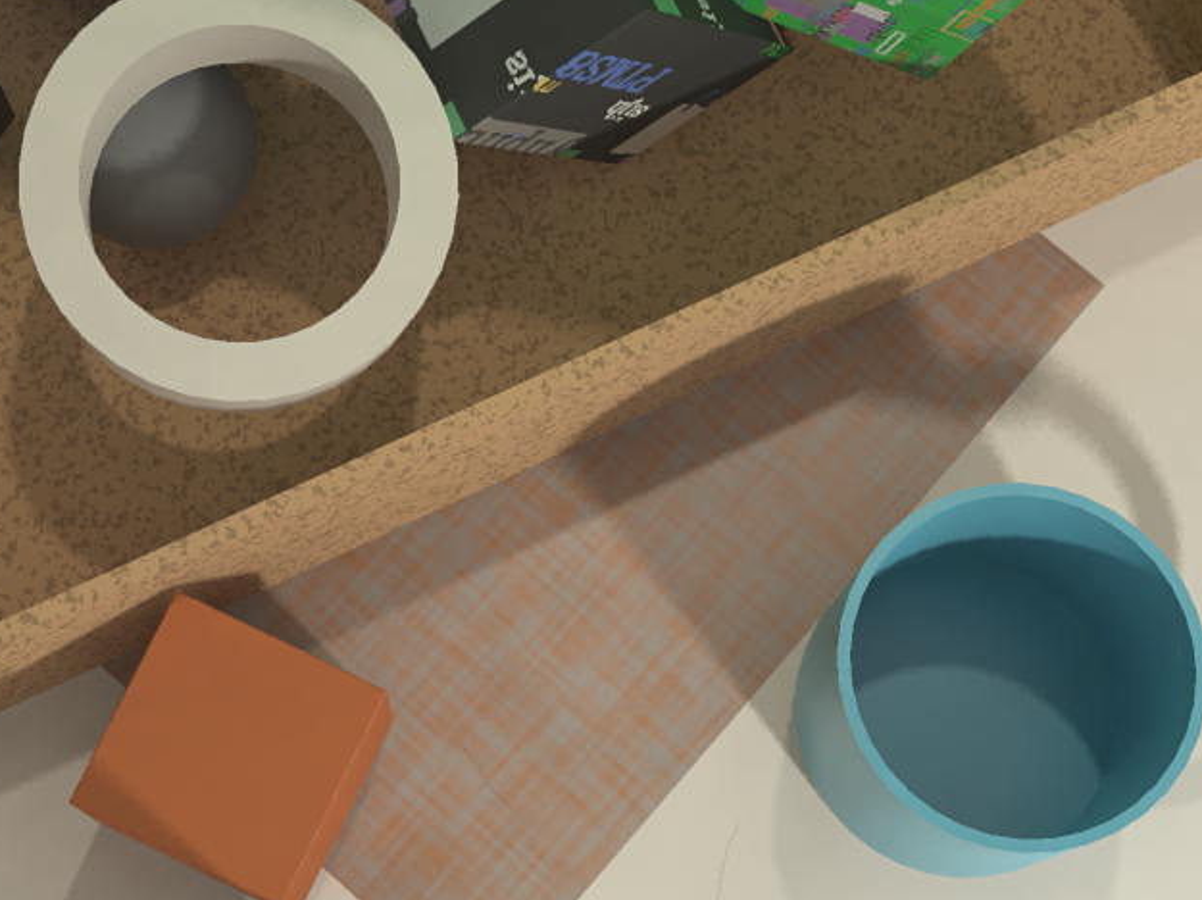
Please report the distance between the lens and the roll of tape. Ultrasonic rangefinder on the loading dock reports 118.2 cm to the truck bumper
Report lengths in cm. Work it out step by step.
True size ~ 10.3 cm
Edges: (65, 49), (406, 322)
Apparent size = sqrt((406 - 65)**2 + (322 - 49)**2) = 437 px
Focal length ~ 2640 px
Depth = focal length * true size / apparent size = 2640 * 10.3 / 437 = 62.2 cm
